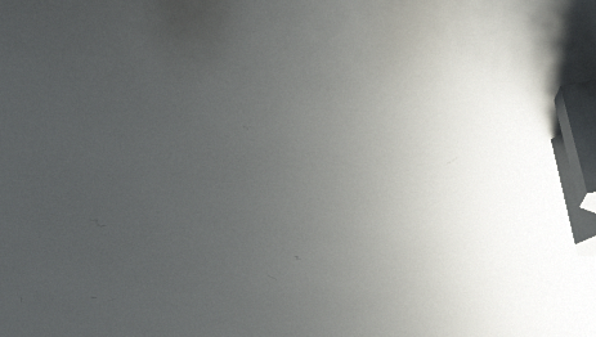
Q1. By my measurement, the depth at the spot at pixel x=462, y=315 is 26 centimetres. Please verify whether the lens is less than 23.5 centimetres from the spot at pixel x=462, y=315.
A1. nope

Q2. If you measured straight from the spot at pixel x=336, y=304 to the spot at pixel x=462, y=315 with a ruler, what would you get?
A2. 3.5 centimetres

